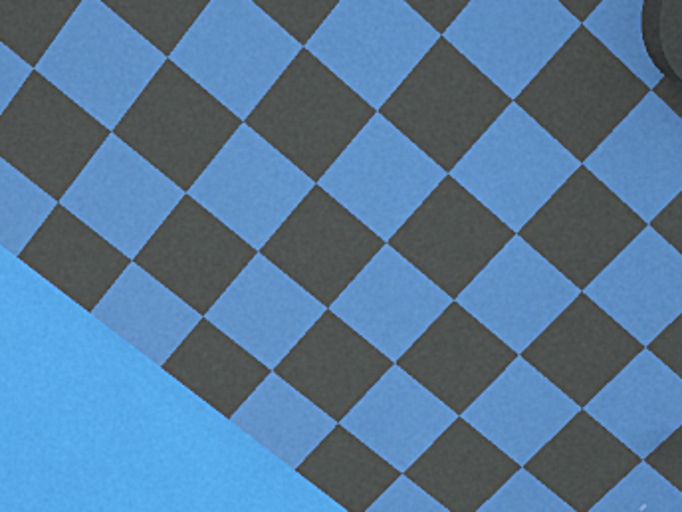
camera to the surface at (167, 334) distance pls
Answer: Approximately 18.5 cm.
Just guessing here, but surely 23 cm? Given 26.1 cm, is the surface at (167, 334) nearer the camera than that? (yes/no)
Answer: yes
